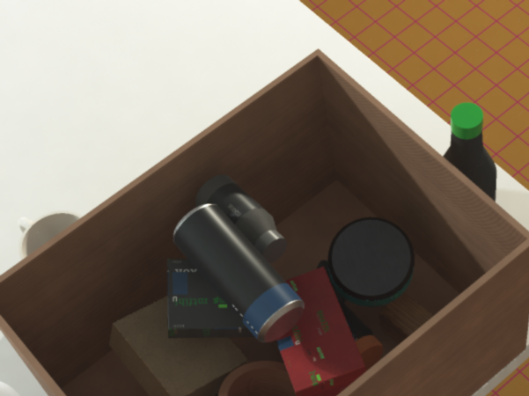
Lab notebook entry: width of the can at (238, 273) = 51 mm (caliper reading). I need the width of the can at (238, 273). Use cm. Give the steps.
True span = 5.1 cm (your figure)
Answer: 5.1 cm
